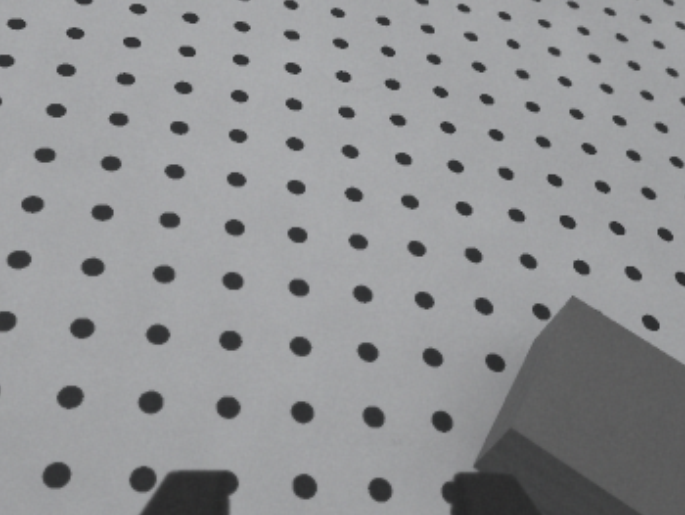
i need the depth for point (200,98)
Roughly 21 cm from the viewpoint.
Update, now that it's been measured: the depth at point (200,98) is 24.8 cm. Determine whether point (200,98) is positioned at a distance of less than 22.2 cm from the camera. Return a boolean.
False
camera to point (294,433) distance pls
19.1 cm.
